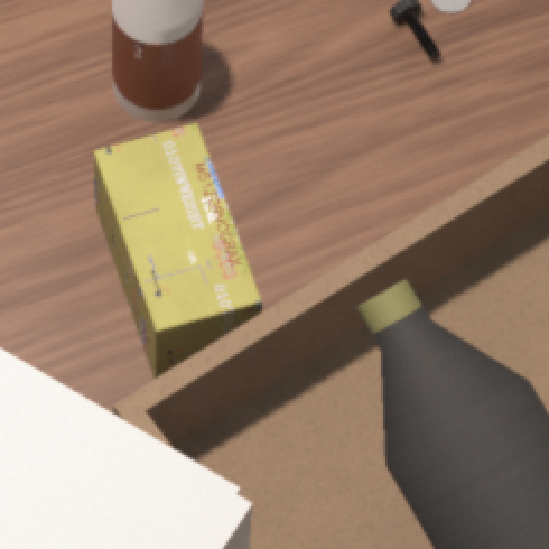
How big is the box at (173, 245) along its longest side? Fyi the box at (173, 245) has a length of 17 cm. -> The true length of the box at (173, 245), not its pixel size, is 17 cm.
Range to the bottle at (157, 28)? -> The bottle at (157, 28) has a depth from the camera of 305 cm.
